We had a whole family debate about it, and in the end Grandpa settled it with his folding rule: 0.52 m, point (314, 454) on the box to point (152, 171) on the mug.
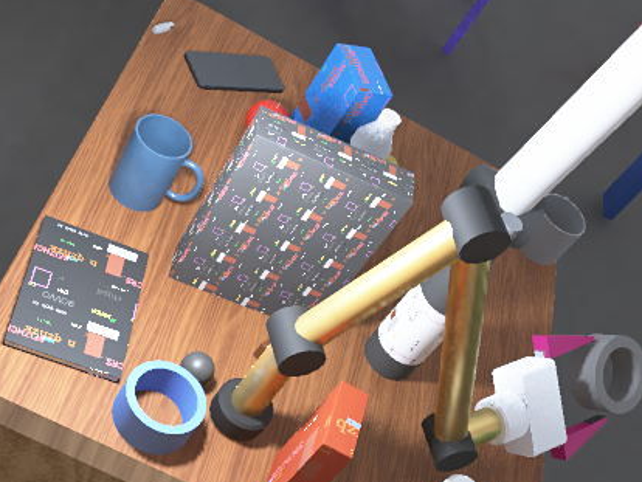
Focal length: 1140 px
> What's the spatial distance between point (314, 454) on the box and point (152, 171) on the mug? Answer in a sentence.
A string stretched from point (314, 454) on the box to point (152, 171) on the mug would measure 0.52 m.
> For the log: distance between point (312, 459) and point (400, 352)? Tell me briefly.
Going straight from point (312, 459) to point (400, 352) covers 0.367 m.
